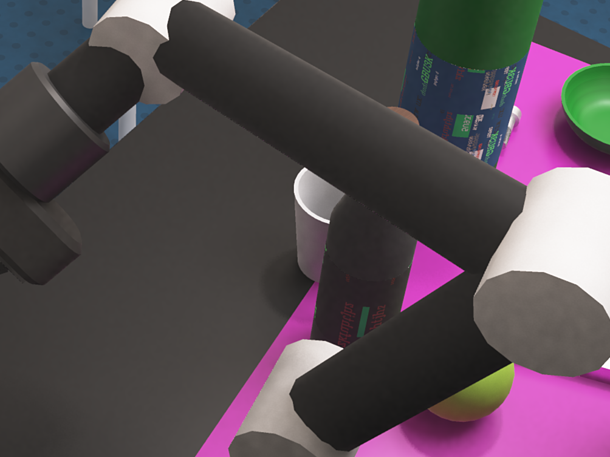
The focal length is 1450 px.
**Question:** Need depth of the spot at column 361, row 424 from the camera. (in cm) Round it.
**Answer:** Maybe 73 cm.

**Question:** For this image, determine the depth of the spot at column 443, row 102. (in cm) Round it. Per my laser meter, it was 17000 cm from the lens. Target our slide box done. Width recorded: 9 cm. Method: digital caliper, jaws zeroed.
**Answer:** About 108 cm, going by the photo. Is 17000 cm a typo?

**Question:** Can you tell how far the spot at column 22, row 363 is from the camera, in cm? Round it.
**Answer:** Maybe 103 cm.

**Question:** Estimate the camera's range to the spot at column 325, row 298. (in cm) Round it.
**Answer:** It's roughly 100 cm from the lens.

